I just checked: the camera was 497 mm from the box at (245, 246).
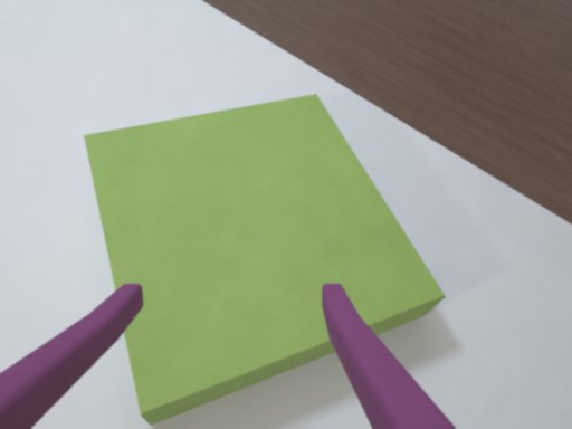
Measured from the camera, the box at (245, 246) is 497 mm away.
